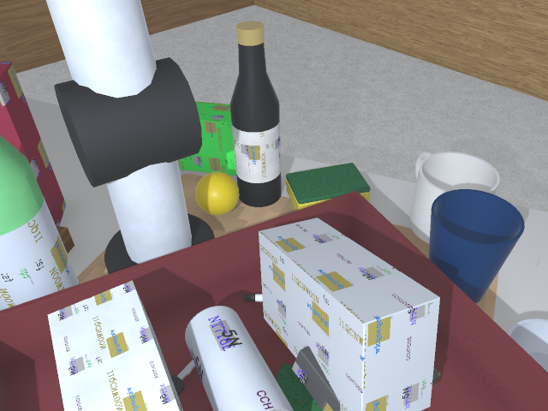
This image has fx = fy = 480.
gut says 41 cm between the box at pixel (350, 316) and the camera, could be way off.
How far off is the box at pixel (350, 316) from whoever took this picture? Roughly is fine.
32 cm
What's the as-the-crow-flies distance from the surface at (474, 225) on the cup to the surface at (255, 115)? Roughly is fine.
27 cm
